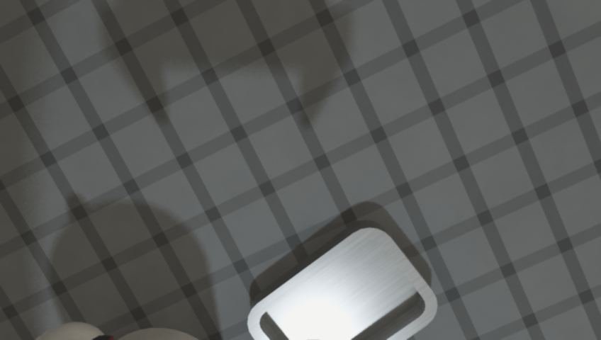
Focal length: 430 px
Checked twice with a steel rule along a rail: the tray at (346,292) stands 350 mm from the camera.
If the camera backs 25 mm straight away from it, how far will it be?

375 mm.

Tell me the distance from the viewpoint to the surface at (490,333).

358 mm.

